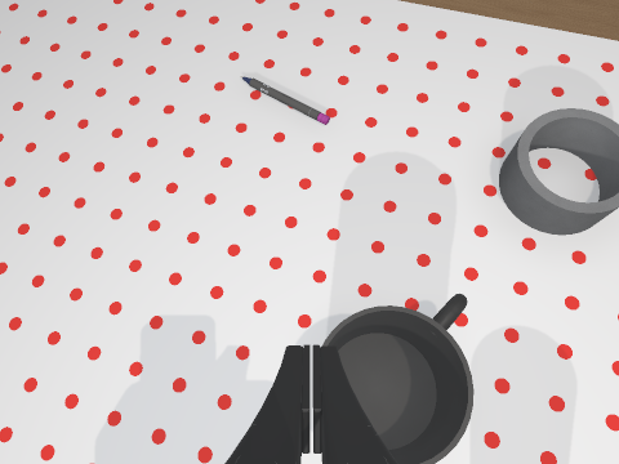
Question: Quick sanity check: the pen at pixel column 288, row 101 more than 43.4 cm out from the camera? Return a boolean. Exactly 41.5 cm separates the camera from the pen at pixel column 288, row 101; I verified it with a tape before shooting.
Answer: false

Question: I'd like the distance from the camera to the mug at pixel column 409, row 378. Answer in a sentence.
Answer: The depth is 33 cm.

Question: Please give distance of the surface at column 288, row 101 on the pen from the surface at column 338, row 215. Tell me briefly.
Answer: Straight line: 11.8 cm.

